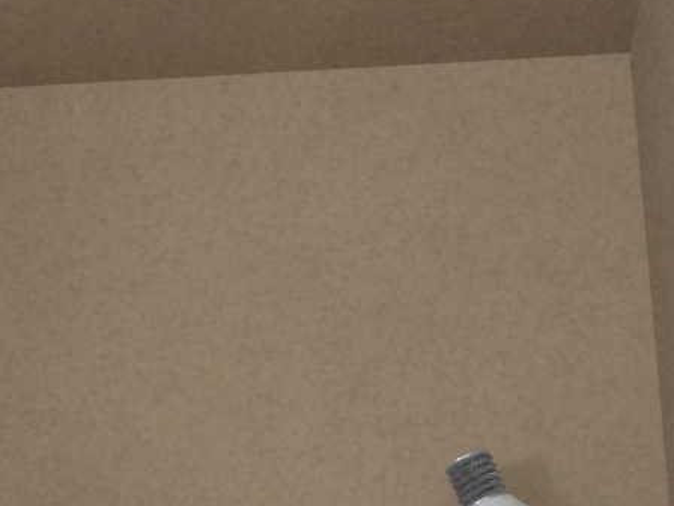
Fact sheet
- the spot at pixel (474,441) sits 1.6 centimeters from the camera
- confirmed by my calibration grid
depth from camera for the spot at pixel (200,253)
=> ~100.6 centimeters
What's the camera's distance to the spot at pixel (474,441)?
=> That 1.6 centimeters doesn't fit this picture. I'd estimate 99.3 centimeters.
